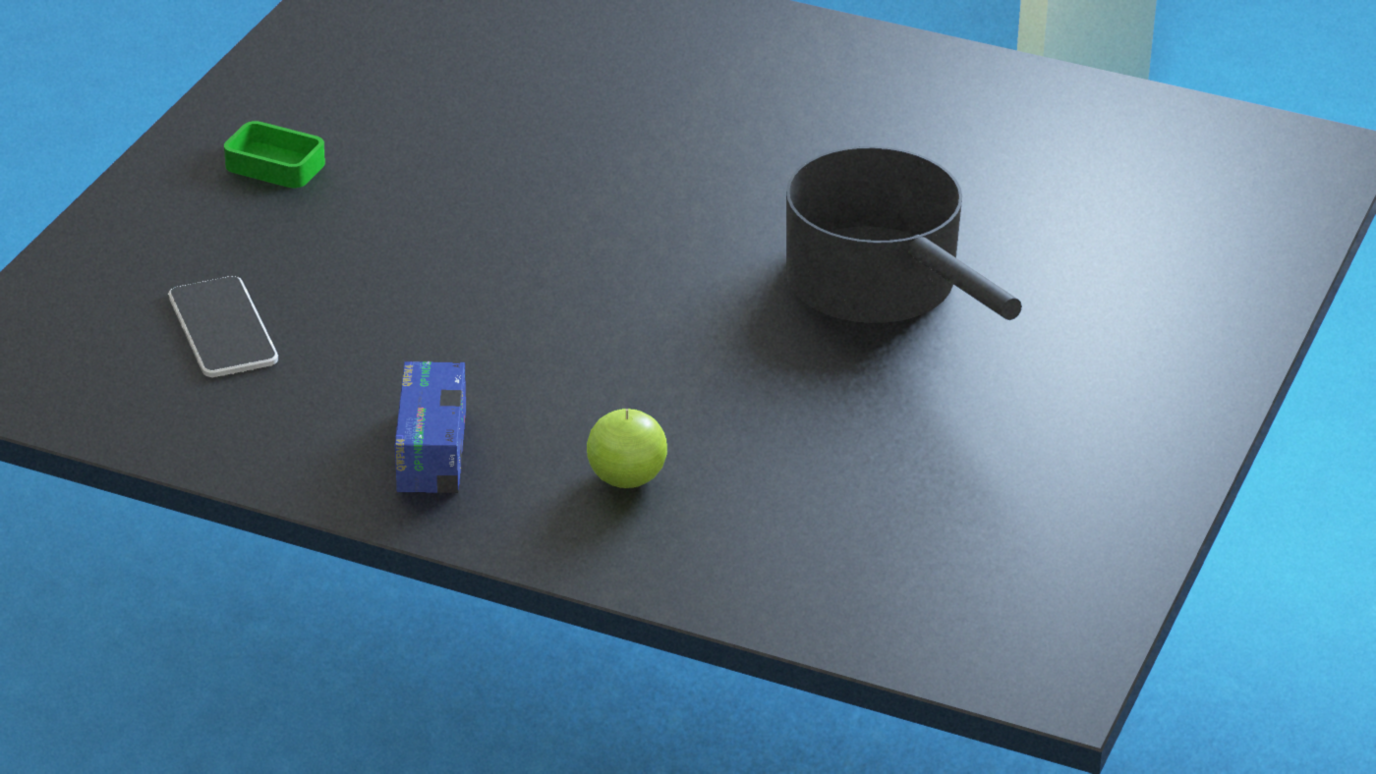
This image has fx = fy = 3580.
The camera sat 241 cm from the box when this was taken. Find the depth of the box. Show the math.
Distance ≈ 241.0 cm (as stated)
Answer: 241.0 cm
